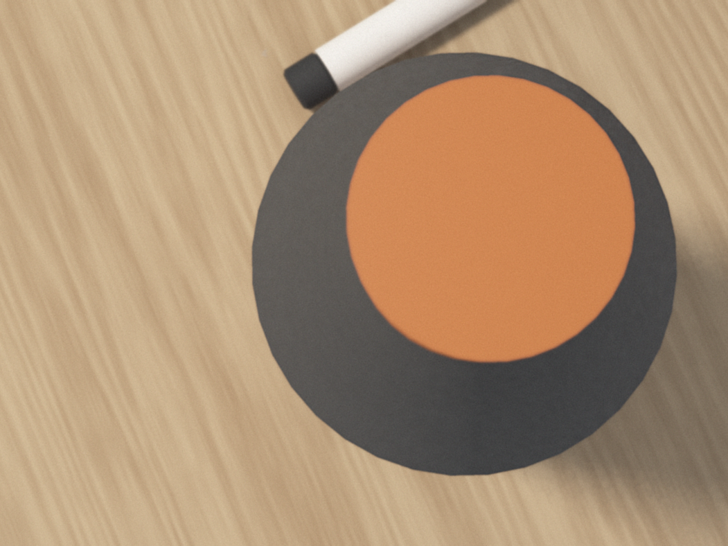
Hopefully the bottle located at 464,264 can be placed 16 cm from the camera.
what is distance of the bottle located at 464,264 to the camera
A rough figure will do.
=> 12 cm
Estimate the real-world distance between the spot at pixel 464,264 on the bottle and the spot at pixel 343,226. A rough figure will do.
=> 3 cm
